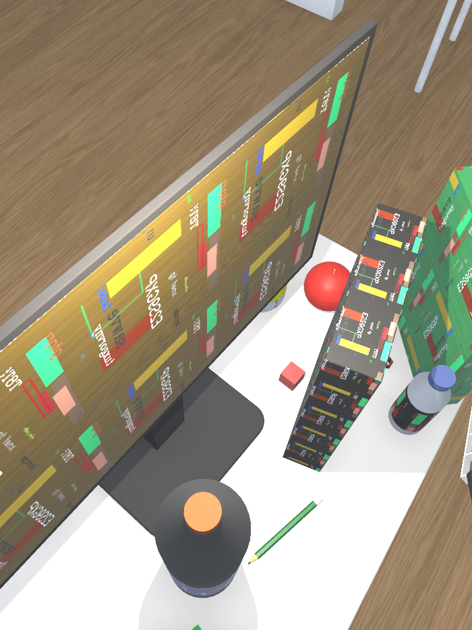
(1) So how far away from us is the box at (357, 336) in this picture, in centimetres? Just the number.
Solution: 53.1
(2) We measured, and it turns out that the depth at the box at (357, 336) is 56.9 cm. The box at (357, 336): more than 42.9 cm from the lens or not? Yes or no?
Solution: Yes.
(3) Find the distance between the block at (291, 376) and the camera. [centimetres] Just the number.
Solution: 88.8
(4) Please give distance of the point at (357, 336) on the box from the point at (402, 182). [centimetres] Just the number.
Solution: 169.4
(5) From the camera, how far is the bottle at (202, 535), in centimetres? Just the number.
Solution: 50.2
